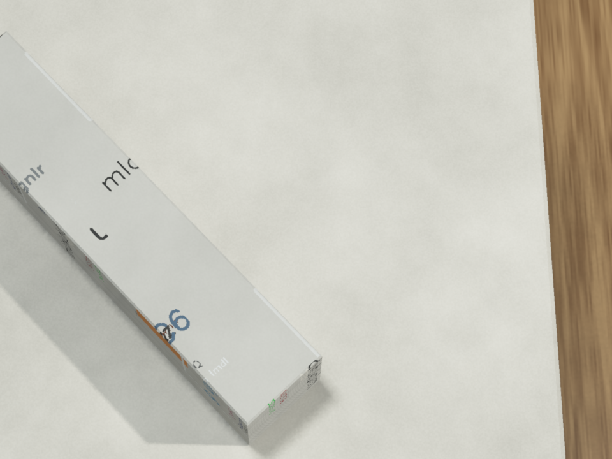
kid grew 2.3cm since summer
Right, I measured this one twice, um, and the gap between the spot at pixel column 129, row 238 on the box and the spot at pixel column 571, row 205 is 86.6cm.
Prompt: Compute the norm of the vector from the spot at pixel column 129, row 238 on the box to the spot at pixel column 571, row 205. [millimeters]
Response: The vector from the spot at pixel column 129, row 238 on the box to the spot at pixel column 571, row 205 has a length of 866 millimeters.

